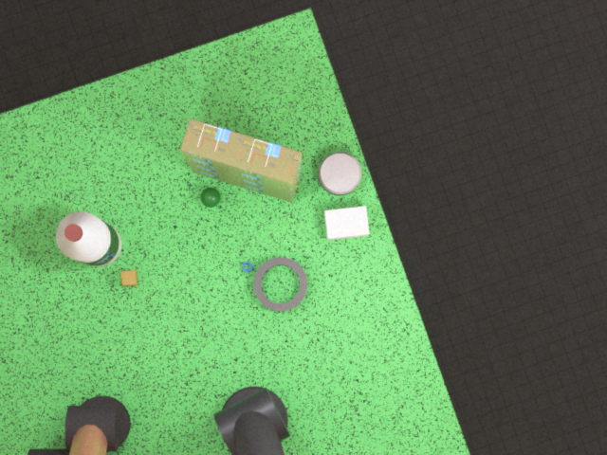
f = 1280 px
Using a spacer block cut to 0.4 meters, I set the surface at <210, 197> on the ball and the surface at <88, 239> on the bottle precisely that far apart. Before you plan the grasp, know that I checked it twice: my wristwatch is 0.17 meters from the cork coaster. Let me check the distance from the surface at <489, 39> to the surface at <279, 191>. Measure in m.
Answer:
Approximately 1.6 meters
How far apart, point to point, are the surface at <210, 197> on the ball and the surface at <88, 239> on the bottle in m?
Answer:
0.4 meters
